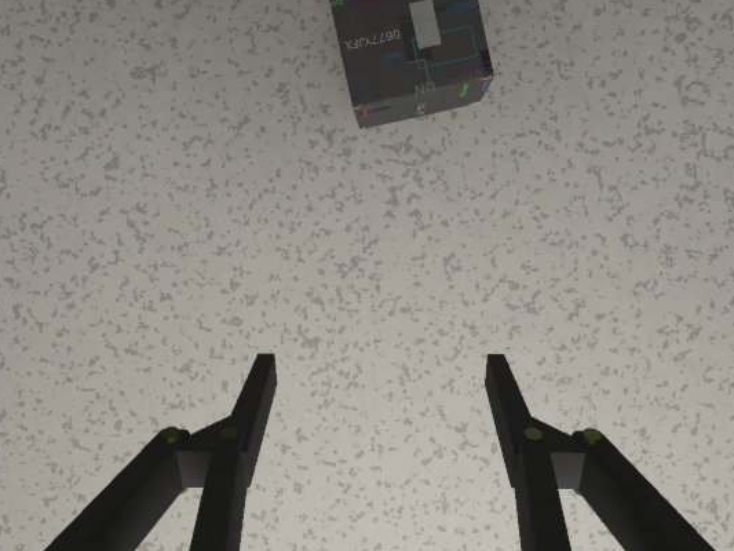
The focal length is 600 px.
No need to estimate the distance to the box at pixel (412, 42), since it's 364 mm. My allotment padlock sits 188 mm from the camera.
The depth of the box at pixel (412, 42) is 364 mm.
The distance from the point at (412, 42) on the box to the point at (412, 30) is 7 mm.
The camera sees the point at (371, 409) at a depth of 447 mm.
